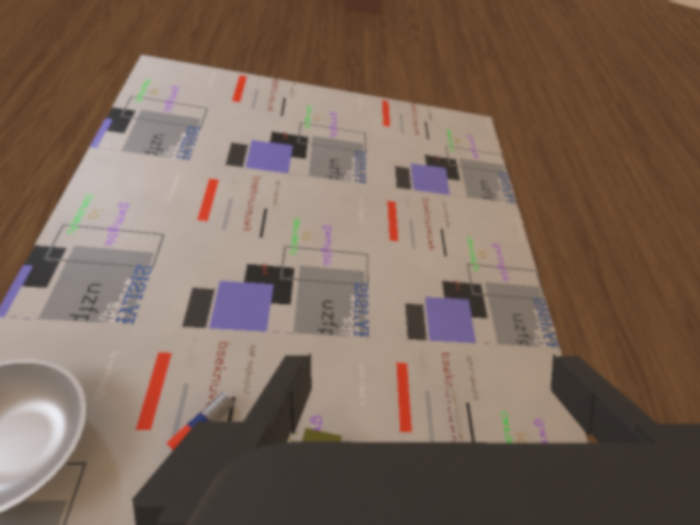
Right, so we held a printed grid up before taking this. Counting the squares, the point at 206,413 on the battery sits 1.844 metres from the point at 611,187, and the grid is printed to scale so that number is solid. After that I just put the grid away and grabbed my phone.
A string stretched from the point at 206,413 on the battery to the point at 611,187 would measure 1.844 metres.
